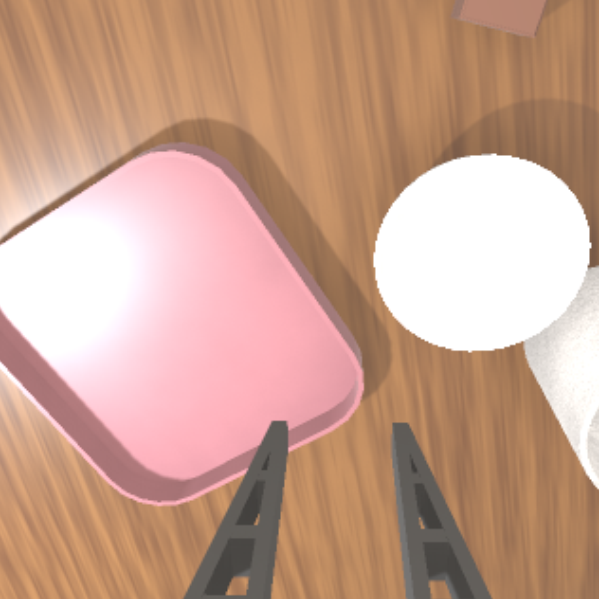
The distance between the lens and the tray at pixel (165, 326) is 33.3 cm.
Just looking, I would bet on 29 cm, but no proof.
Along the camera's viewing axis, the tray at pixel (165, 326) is 33.3 cm out.
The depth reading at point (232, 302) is 32.3 cm.
